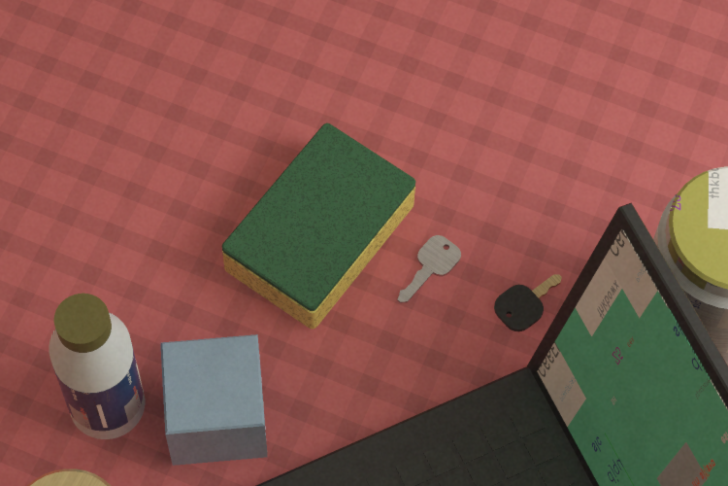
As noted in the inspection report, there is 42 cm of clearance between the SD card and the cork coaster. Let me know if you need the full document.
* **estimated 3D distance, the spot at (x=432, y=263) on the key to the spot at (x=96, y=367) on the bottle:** 24.4 cm
